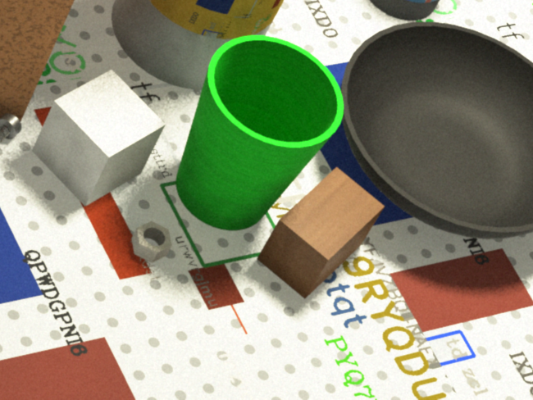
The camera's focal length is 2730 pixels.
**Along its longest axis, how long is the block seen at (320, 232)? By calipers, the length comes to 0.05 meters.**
0.05 meters

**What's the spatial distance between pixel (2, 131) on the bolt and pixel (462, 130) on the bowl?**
~0.21 meters

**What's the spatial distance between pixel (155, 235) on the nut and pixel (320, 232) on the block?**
~0.07 meters

